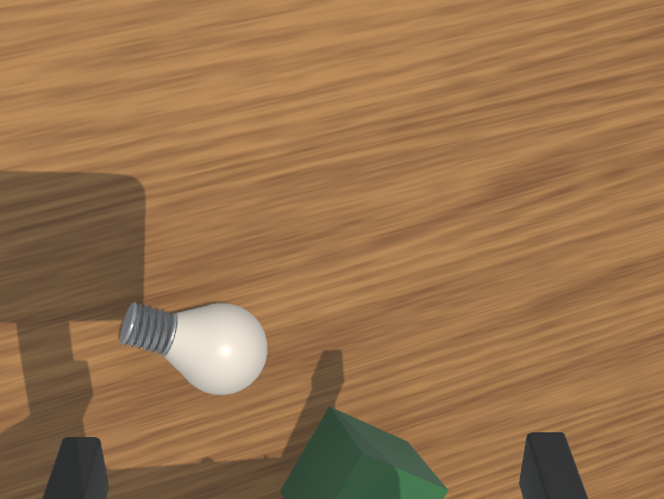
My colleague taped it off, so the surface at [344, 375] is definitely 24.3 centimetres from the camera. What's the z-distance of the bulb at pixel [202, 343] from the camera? 20.7 centimetres.
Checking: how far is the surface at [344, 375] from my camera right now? 24.3 centimetres.
